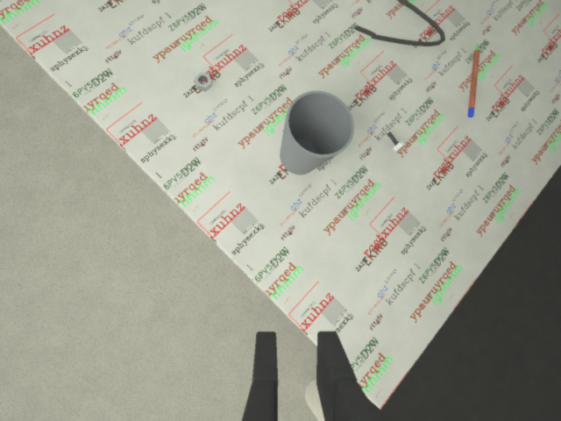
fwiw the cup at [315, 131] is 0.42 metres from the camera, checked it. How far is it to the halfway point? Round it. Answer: 0.21 metres.
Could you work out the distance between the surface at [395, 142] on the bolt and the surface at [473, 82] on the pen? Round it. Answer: 0.18 metres.
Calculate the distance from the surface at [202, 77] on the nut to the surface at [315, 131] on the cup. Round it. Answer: 0.16 metres.
